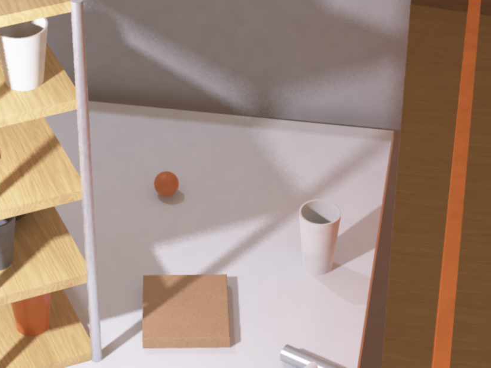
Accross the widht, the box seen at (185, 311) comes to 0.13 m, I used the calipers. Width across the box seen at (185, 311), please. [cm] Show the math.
Physical size ~ 13.0 cm, as given
So the width is 13.0 cm.
